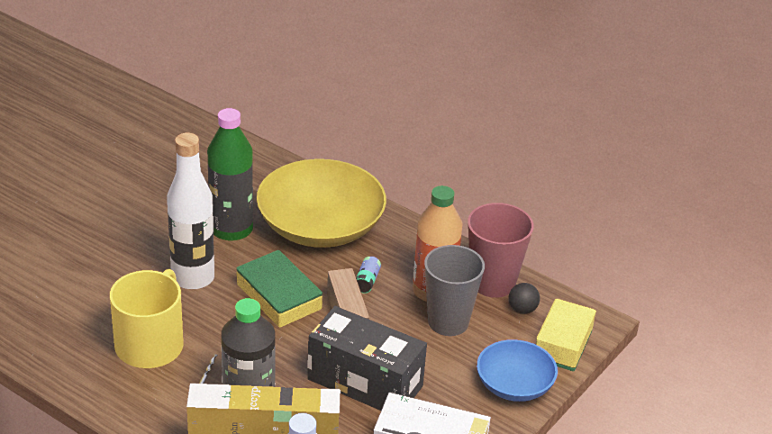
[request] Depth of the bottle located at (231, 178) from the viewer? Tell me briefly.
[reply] Along the camera's viewing axis, the bottle located at (231, 178) is 2.08 m out.
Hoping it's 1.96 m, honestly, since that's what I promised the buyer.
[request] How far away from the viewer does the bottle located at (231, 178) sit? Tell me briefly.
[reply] The camera sees the bottle located at (231, 178) at a depth of 2.08 m.
